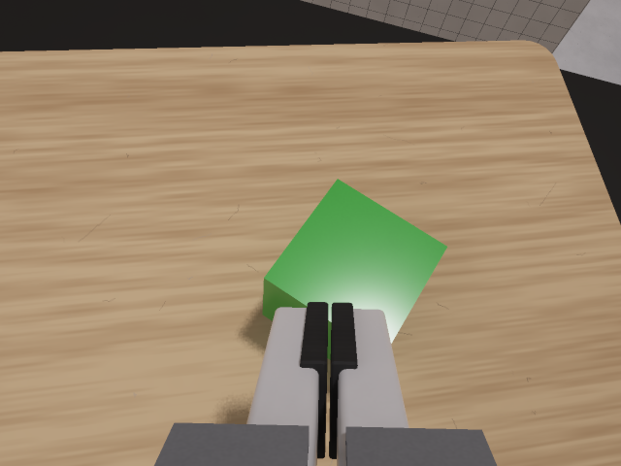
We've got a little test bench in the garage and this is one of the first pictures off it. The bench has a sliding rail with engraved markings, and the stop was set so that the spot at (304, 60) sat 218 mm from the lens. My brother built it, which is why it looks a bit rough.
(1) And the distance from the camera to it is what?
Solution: 218 mm
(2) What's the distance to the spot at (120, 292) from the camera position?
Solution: Roughly 172 mm
